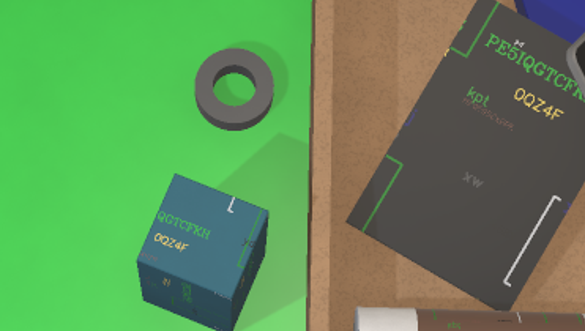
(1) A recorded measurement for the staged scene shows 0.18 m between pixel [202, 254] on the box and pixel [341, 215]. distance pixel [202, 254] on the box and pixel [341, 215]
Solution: 0.18 m
